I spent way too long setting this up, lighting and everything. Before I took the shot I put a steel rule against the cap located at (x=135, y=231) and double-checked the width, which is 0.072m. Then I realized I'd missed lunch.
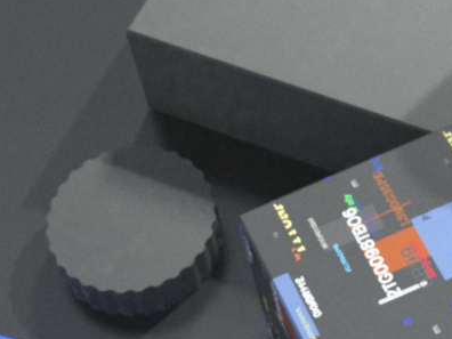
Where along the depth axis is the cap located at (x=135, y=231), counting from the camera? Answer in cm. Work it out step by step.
Actual span ≈ 7.2 cm (as stated)
Opposite edges: (53, 255), (215, 206)
Span in the image = √((215 - 53)² + (255 - 206)²) = 169 px
Focal length ≈ 1910 px
Distance from the camera = focal length × actual span / span in the image = 1910 × 7.2 / 169 = 81.4 cm
